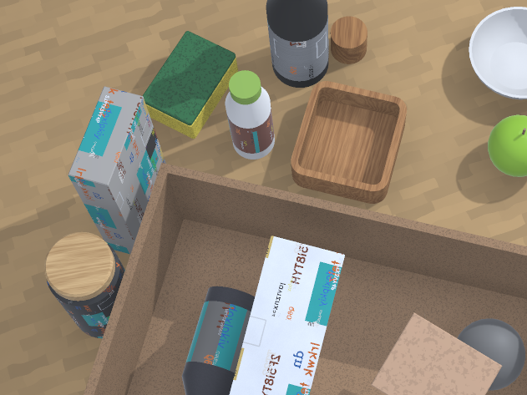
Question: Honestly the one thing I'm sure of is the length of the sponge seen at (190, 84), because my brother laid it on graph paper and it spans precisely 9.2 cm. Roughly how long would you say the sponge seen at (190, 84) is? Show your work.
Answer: Actual span ≈ 9.2 cm (as stated)
No estimate is needed, so the answer is 9.2 cm.
